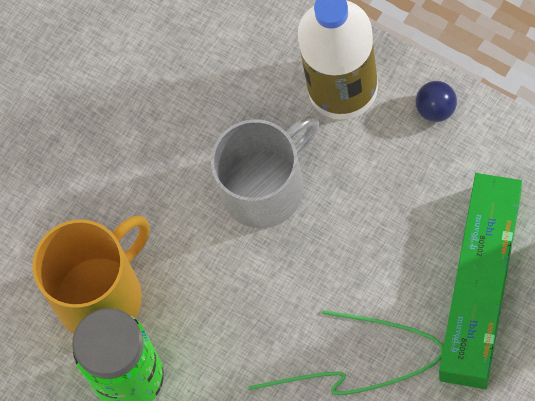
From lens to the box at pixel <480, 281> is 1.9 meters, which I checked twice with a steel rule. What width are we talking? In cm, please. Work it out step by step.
Depth ≈ 190.0 cm (given)
Endpoints: (456, 276), (504, 284)
Size in the image = √((504 − 456)² + (284 − 276)²) = 49 px
Focal length ≈ 2120 px
Physical size = depth × size in the image ÷ focal length = 190.0 × 49 ÷ 2120 = 4.4 cm
